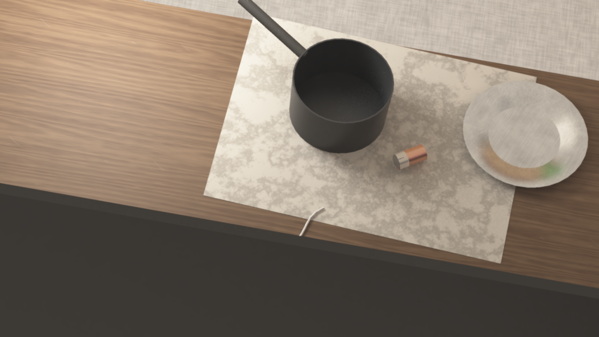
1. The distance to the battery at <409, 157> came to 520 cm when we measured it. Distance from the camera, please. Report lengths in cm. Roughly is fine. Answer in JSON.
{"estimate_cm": 520}
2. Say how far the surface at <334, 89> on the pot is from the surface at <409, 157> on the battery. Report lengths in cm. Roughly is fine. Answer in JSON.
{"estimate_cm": 26}
